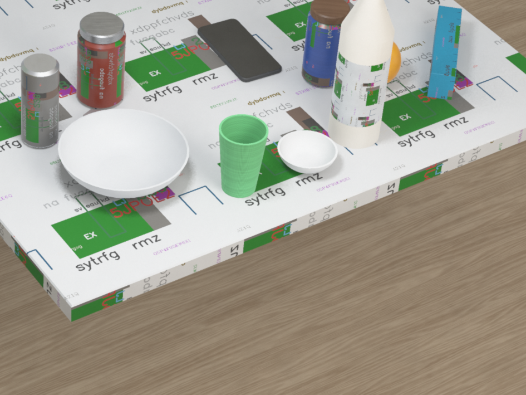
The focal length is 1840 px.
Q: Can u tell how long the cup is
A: 0.12 metres
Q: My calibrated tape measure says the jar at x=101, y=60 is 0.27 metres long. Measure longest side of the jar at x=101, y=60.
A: 0.27 metres
